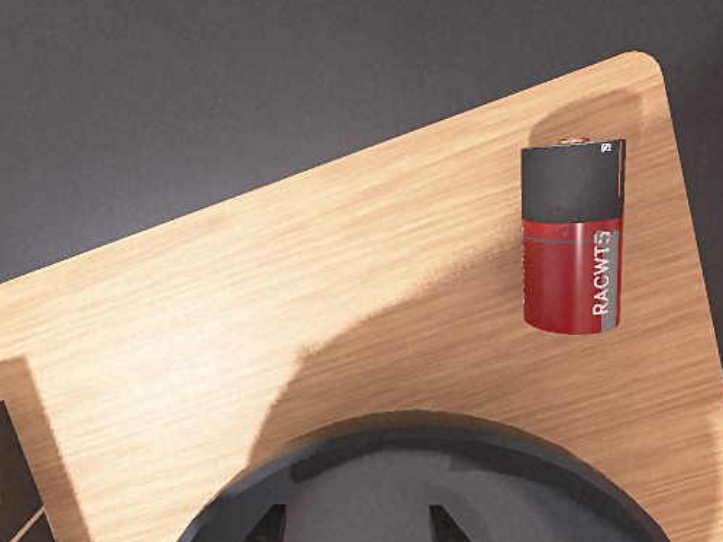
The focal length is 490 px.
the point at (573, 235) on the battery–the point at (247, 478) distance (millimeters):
102
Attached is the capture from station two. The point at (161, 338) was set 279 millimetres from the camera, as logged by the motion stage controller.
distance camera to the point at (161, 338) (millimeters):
279
